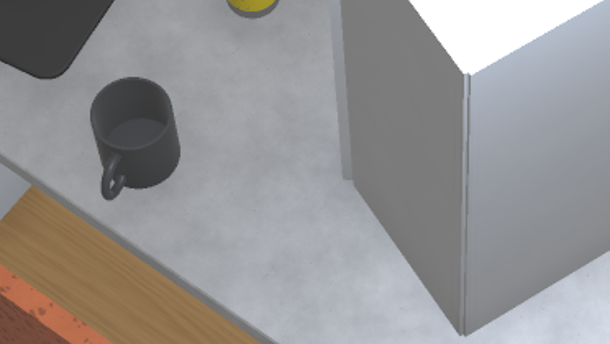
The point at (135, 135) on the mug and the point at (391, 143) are 37 centimeters apart.
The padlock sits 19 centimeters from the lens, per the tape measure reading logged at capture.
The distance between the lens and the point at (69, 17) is 270 centimeters.
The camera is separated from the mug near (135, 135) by 264 centimeters.
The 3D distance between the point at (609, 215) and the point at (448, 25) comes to 48 centimeters.
